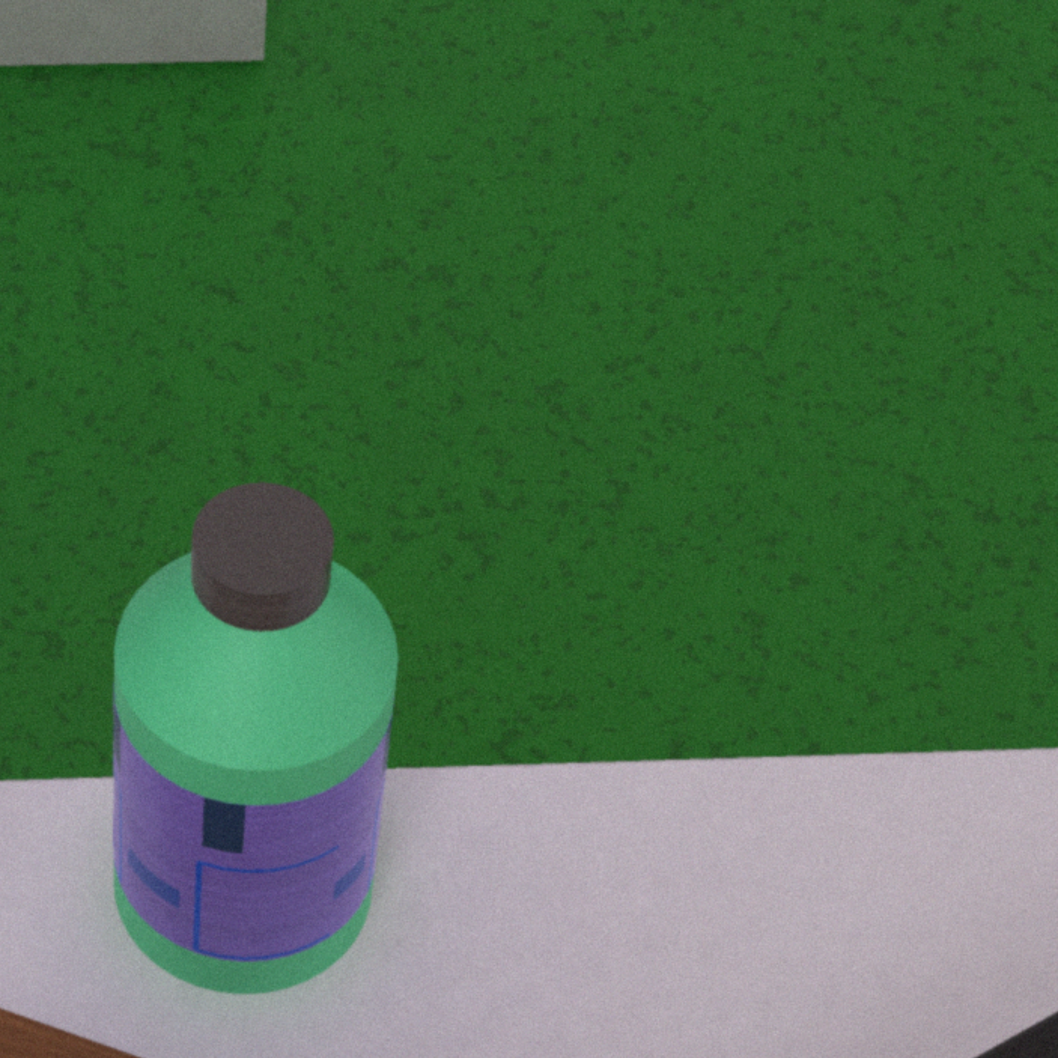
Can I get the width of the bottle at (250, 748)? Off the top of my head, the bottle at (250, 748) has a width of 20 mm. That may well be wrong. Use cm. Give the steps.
Depth ≈ 80.0 cm
Edge pixels: (113, 735), (388, 741)
Size in the image = √((388 - 113)² + (741 - 735)²) = 275 px
Focal length ≈ 3620 px
True size = depth × size in the image / focal length = 80.0 × 275 / 3620 = 6.1 cm
